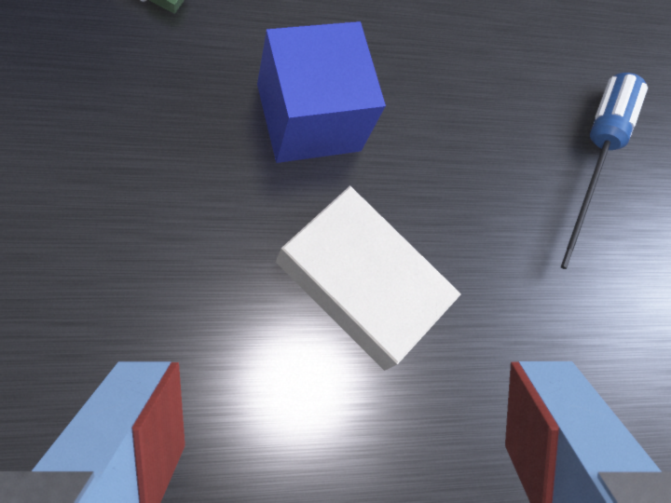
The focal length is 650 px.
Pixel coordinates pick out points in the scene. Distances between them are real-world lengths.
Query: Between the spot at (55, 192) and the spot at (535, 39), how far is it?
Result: 25.1 centimetres.
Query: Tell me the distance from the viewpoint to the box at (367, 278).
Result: 26.1 centimetres.
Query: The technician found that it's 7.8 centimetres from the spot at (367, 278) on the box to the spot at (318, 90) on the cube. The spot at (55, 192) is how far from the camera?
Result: 26.7 centimetres.
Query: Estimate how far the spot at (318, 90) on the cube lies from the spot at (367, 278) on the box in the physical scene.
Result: 7.8 centimetres.
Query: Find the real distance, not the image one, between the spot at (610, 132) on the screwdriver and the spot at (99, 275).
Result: 24.6 centimetres.
